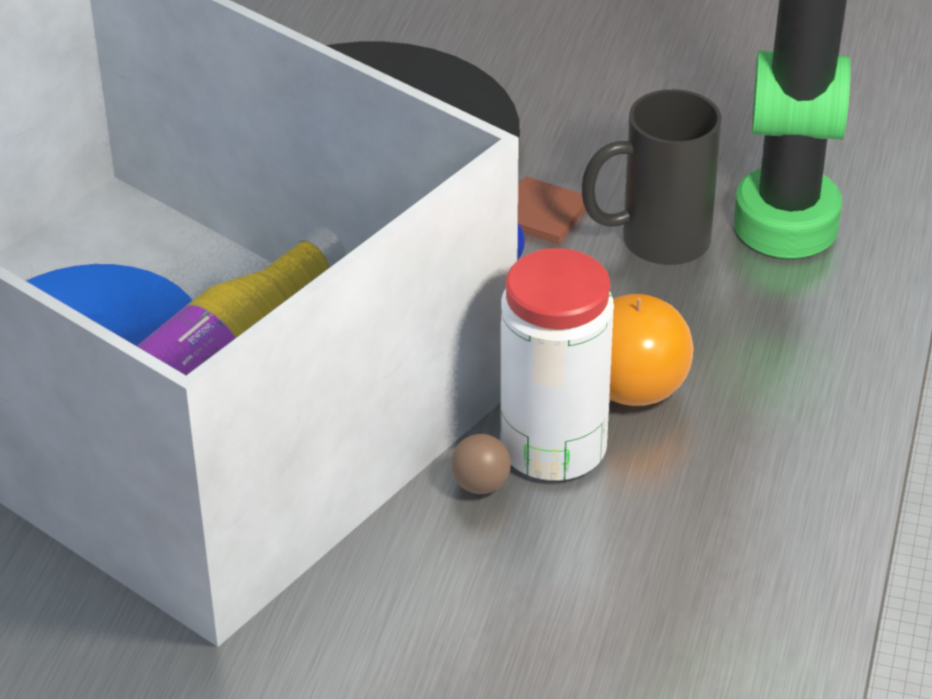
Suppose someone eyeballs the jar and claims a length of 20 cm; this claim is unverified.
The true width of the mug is 10 cm.
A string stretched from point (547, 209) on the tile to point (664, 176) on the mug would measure 12 cm.
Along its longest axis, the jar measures 16 cm.
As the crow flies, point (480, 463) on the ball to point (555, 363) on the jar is 9 cm.
